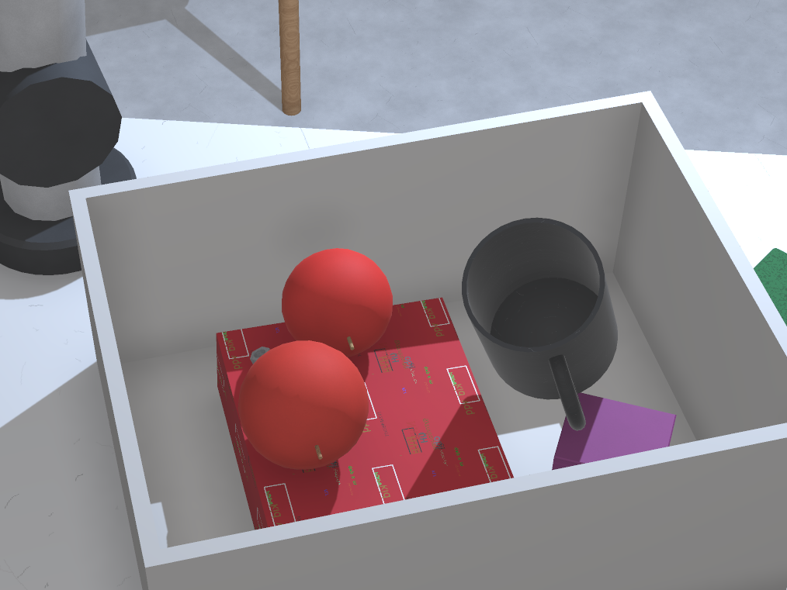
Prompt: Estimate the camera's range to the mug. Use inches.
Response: Around 43.1 in.

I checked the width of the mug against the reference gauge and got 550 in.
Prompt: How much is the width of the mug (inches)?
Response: It looks closer to 3.3 in, so I'd double-check that 550 in.

